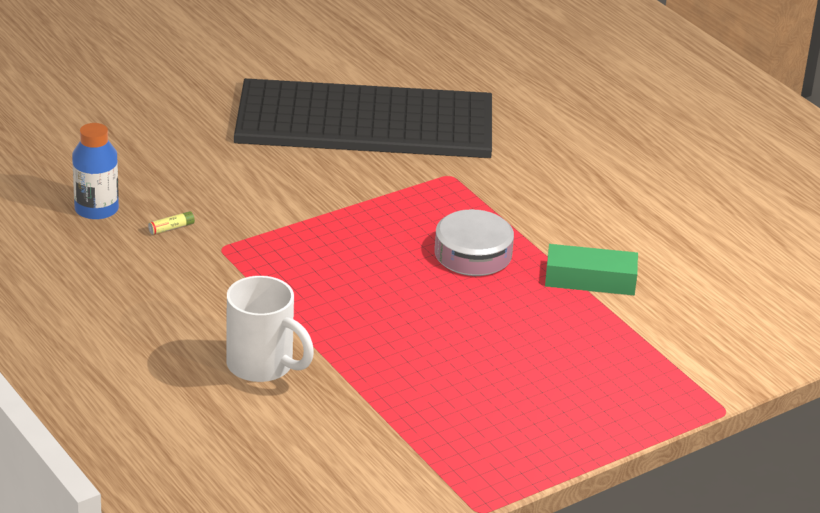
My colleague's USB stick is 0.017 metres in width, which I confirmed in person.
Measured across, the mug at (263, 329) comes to 0.08 metres.
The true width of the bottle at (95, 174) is 0.05 metres.
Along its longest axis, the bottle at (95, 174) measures 0.11 metres.
